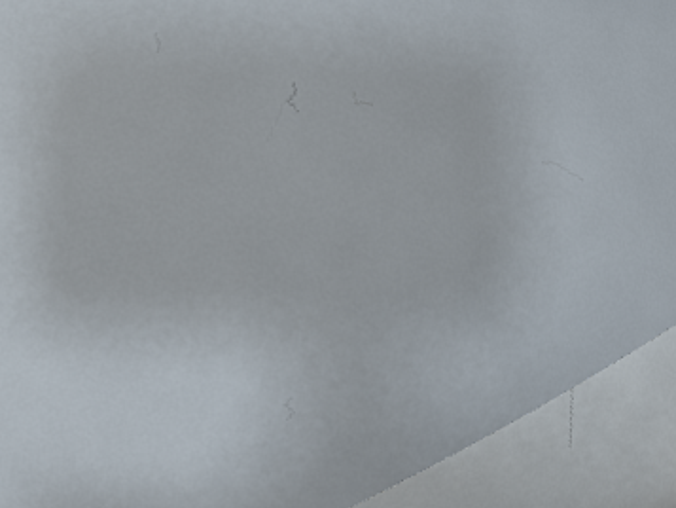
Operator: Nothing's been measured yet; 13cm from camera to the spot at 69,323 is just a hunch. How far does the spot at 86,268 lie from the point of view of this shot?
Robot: around 11.7cm
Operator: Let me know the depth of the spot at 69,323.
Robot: around 11.6cm
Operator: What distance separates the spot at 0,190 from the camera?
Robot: around 11.4cm
